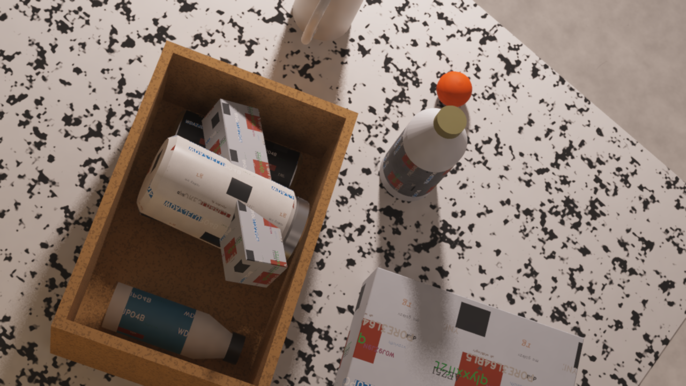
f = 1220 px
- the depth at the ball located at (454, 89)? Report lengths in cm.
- 133.6 cm
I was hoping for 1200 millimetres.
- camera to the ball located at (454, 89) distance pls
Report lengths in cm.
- 133.6 cm
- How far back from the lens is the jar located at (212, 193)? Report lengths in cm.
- 112.1 cm
